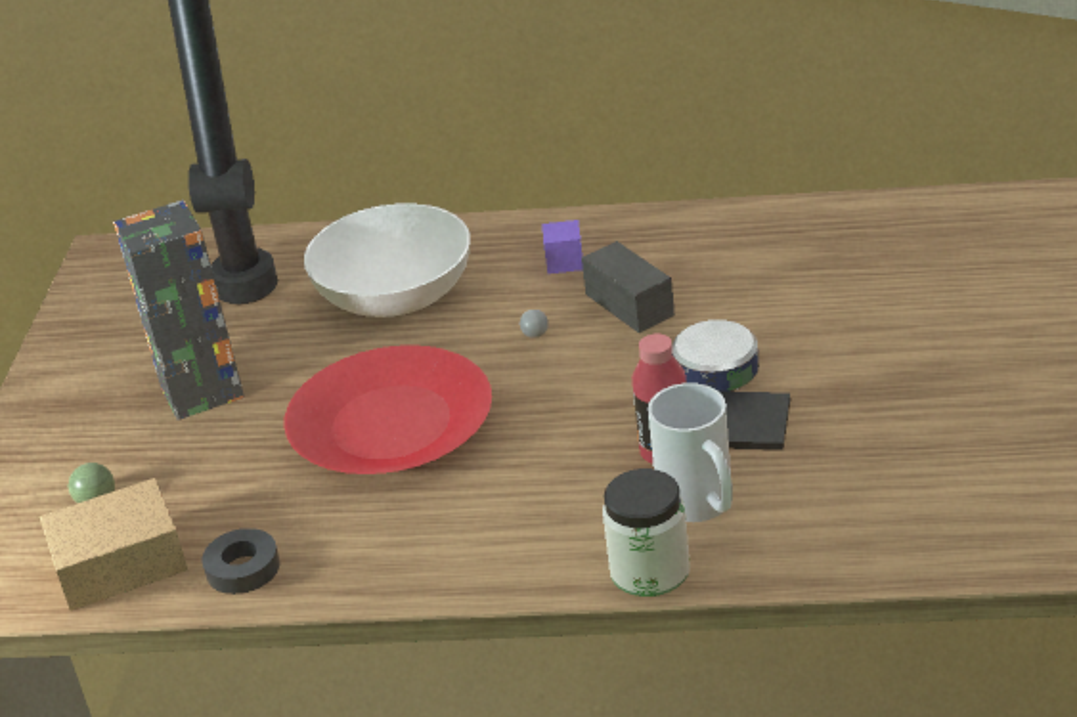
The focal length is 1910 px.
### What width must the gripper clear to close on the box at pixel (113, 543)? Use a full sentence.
The box at pixel (113, 543) measures 0.11m across.

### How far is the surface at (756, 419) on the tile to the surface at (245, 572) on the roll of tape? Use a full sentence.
In the real scene, the surface at (756, 419) on the tile and the surface at (245, 572) on the roll of tape are separated by 0.5m, point to point.

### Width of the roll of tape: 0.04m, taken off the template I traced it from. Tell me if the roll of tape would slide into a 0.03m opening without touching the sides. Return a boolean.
false

